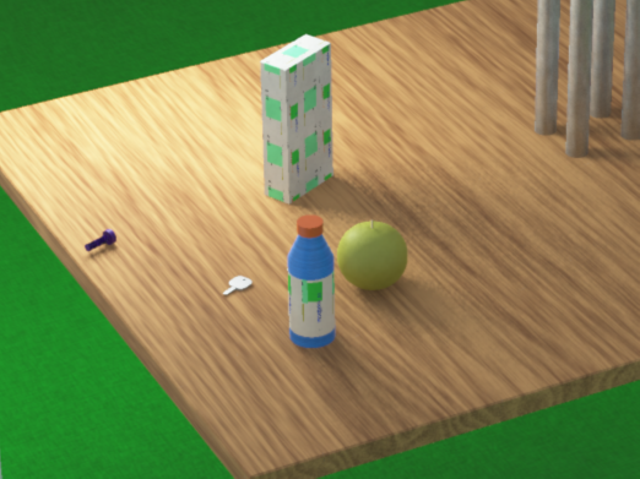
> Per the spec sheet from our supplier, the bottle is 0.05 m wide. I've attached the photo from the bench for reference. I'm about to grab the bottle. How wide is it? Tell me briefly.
0.05 m wide.
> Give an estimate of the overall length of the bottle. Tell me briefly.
0.15 m.
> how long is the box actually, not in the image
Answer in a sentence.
It's 0.19 m long.
